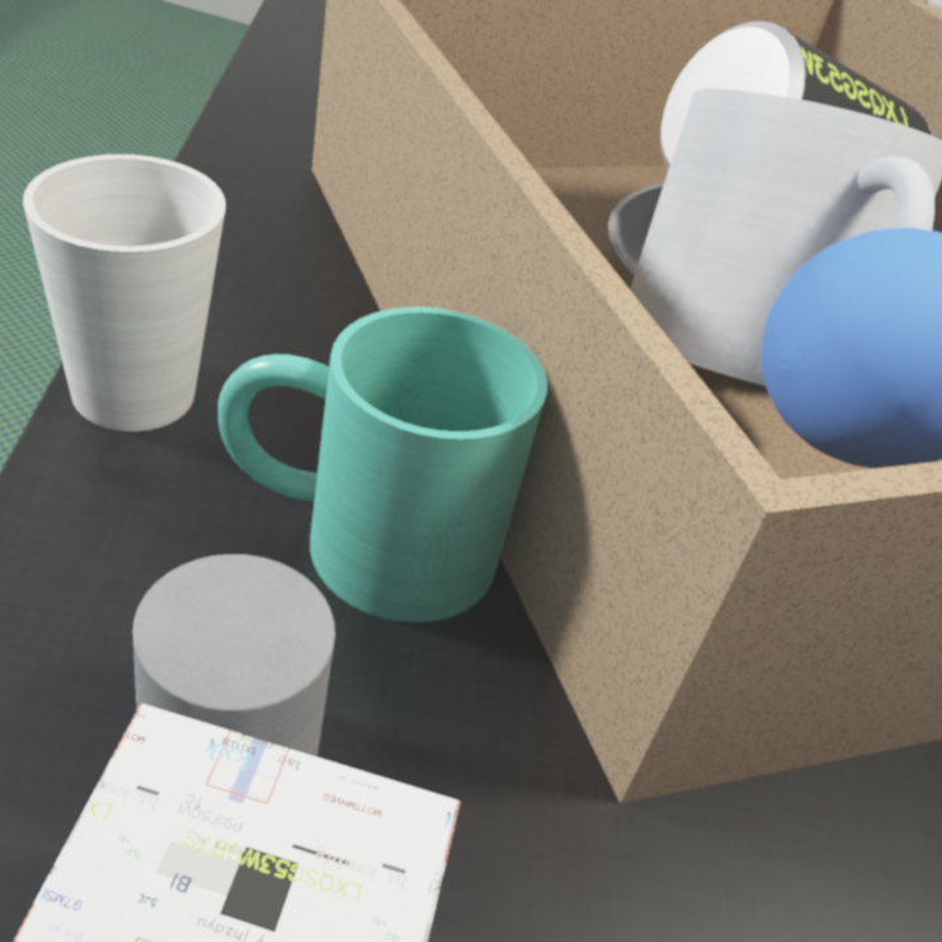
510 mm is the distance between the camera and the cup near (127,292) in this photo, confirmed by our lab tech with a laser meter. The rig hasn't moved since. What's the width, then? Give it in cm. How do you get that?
Distance ≈ 51.0 cm (as stated)
Edge pixels: (50, 310), (213, 269)
Size in the image = √((213 - 50)² + (310 - 269)²) = 168 px
Focal length ≈ 1070 px
Physical size = distance · size in the image / focal length = 51.0 · 168 / 1070 = 8.0 cm
